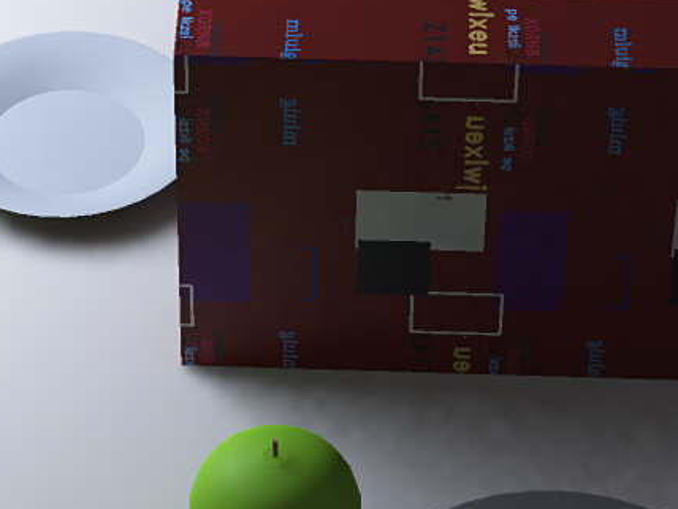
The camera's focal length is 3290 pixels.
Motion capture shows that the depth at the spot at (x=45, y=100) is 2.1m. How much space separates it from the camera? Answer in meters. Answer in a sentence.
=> The distance from the camera to the spot at (x=45, y=100) is 2.1m.
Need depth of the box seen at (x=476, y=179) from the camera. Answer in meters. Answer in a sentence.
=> The camera is separated from the box seen at (x=476, y=179) by 1.83m.
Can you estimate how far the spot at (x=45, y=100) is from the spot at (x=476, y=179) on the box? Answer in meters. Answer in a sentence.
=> Taking depth into account, the spot at (x=476, y=179) on the box and the spot at (x=45, y=100) are 0.38m apart.
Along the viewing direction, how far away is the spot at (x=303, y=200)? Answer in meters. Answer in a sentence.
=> The spot at (x=303, y=200) is at a depth of 1.84m.
